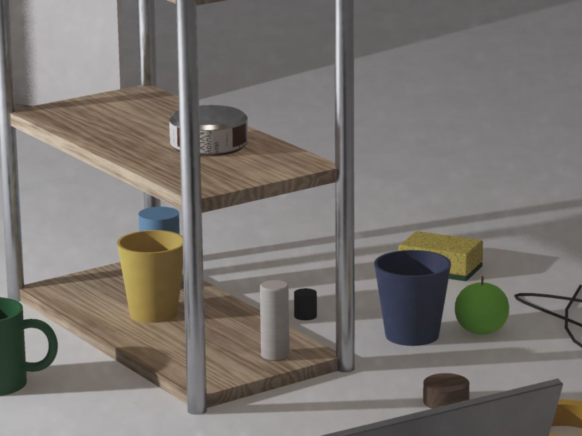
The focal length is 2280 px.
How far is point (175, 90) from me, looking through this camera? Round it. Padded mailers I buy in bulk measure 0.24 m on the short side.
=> approximately 3.5 m
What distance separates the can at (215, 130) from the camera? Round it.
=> approximately 2.4 m
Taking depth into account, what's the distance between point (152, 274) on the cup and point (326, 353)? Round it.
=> approximately 0.2 m
